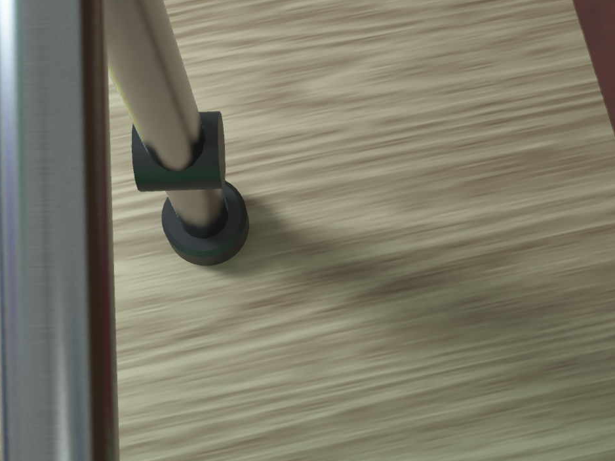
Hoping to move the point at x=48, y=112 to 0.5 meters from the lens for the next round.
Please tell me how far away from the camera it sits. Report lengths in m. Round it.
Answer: 0.37 meters.
